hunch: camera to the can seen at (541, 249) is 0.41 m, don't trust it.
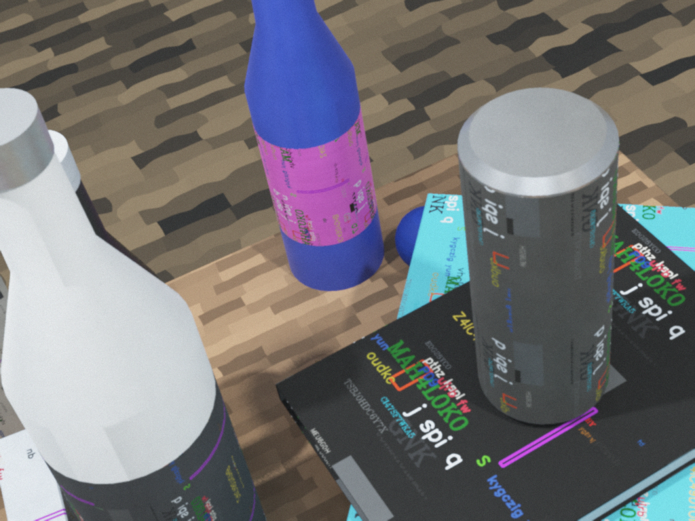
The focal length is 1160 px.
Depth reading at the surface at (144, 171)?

About 1.73 m

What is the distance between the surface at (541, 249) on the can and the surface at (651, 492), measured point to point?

About 0.125 m

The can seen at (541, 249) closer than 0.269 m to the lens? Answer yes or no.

No

